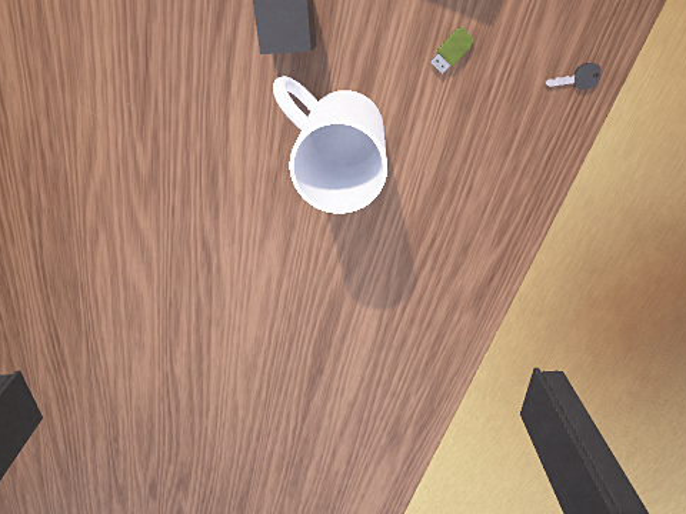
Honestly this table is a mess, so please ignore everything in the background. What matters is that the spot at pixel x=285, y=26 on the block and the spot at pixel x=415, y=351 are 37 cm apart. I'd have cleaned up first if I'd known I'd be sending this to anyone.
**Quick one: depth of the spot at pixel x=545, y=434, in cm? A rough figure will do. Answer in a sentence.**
It's 8 cm away.

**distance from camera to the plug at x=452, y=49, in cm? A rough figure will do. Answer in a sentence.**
The camera is 36 cm from the plug at x=452, y=49.

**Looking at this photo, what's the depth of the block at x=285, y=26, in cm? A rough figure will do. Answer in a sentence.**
It's 33 cm away.

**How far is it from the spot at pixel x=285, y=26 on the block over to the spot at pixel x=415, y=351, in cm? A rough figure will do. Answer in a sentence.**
You said it's 37 cm.

